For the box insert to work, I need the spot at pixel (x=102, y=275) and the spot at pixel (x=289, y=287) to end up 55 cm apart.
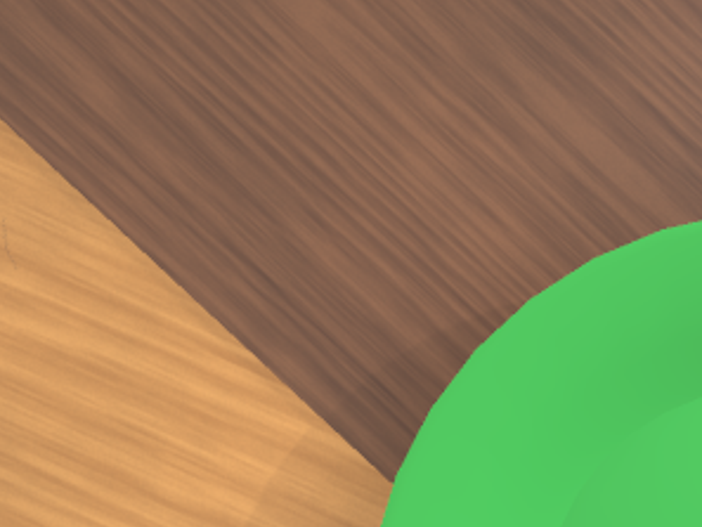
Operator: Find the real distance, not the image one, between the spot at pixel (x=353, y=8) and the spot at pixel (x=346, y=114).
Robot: approx. 2.8 cm
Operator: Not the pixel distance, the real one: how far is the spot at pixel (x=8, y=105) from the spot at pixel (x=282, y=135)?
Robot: approx. 7.1 cm
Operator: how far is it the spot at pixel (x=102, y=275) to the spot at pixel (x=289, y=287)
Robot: approx. 4.9 cm
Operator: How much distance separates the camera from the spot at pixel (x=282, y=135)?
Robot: approx. 26.3 cm
